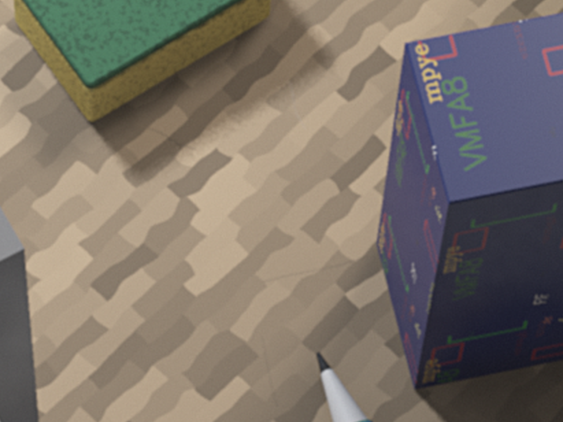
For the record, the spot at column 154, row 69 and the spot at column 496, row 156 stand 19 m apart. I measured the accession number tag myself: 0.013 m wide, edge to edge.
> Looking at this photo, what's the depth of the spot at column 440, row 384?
Approximately 1.52 m.
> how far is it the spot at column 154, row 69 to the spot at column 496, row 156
It looks closer to 0.25 m, so I'd double-check that 19 m.
